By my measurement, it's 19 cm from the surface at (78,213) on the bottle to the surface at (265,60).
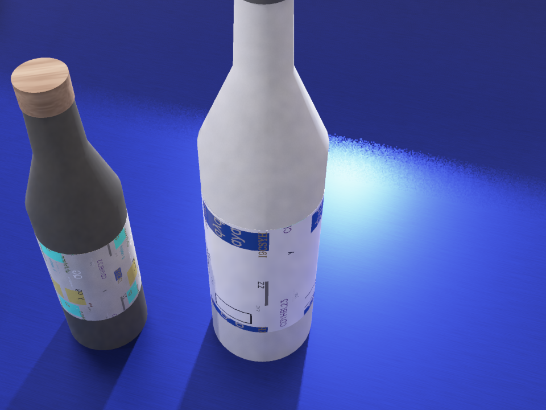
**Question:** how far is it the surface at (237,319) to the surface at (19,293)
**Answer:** 23.8 cm

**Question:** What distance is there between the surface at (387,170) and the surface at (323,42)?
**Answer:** 25.5 cm

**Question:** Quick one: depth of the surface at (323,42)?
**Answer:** 98.4 cm

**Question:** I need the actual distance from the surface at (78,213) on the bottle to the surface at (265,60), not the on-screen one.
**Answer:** 19 cm

